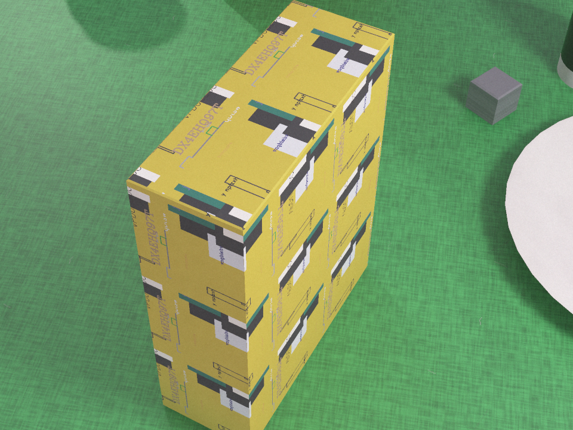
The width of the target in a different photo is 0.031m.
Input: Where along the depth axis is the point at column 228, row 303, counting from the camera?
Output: 0.464m
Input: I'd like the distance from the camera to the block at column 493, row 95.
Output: 0.738m
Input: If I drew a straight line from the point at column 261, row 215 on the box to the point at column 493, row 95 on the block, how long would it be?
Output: 0.364m
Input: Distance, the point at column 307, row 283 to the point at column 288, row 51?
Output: 0.131m
